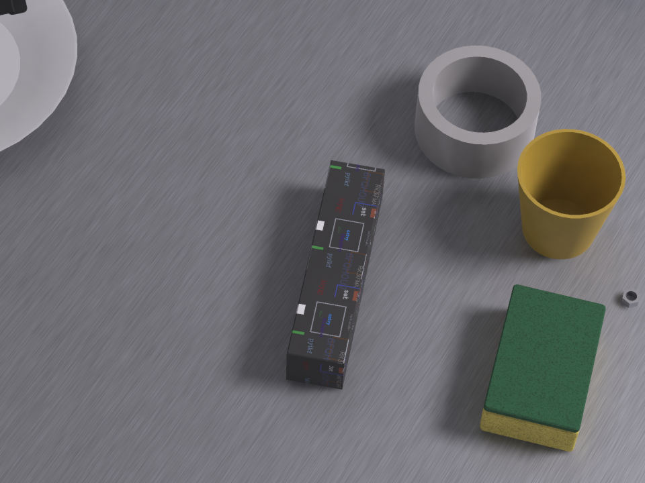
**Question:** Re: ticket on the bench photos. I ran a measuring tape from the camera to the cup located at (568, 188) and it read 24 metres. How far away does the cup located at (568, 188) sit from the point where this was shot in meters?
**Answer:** Roughly 1.58 metres. The 24 metres figure must have the wrong number or unit.

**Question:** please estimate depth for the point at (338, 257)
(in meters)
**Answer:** 1.51 metres

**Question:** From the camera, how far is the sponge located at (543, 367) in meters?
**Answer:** 1.47 metres

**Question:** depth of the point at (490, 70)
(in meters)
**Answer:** 1.62 metres

